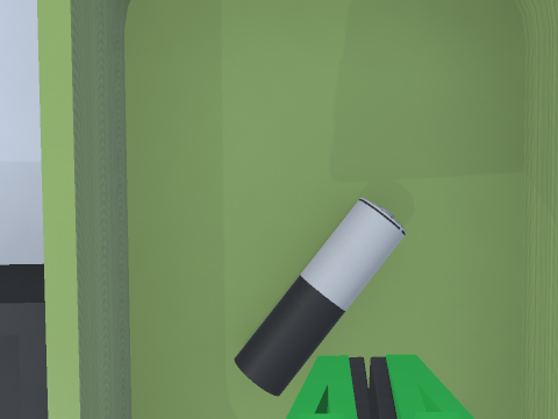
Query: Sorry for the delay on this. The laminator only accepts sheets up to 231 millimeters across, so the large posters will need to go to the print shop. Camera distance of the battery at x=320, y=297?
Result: about 196 millimeters
